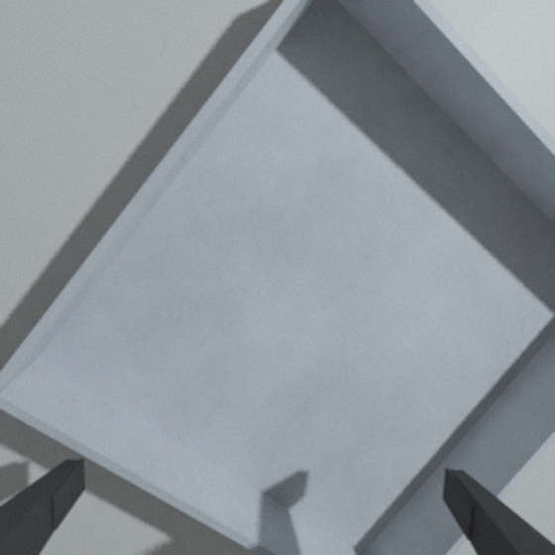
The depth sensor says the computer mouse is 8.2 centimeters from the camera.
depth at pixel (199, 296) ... 14.6 centimeters
